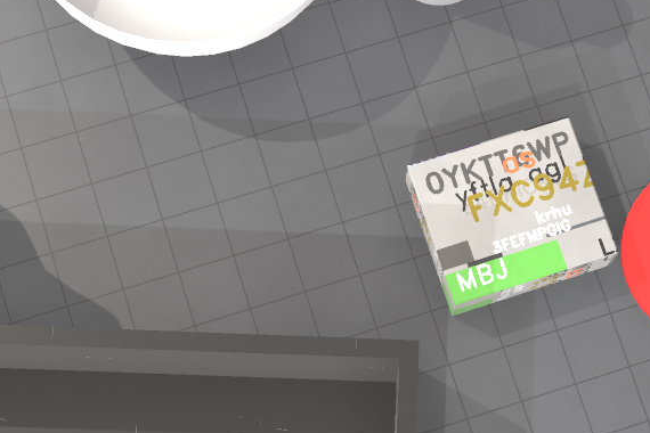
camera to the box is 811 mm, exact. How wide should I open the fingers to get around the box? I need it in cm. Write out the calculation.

Depth ≈ 81.1 cm, as given
Edge pixels: (426, 241), (593, 187)
Apparent size = √((593 - 426)² + (241 - 187)²) = 176 px
Focal length ≈ 1610 px
True size = depth × apparent size / focal length = 81.1 × 176 / 1610 = 8.9 cm
